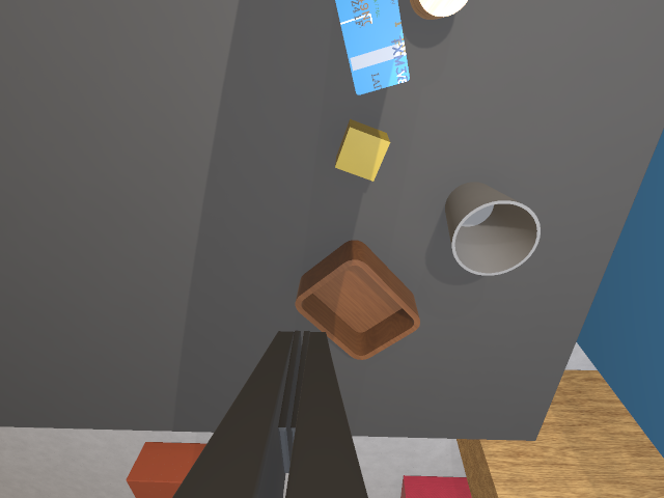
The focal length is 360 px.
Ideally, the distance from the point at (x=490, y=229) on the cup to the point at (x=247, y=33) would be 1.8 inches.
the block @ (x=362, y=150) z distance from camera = 13.9 inches
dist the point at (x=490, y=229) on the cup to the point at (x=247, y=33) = 12.7 inches
